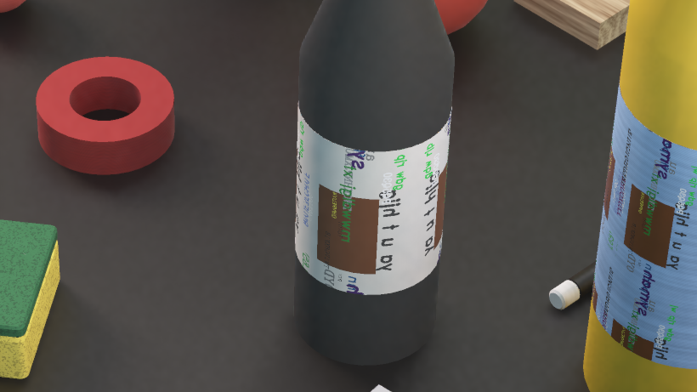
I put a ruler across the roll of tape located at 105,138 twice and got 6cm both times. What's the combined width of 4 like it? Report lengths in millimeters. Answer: 240 mm
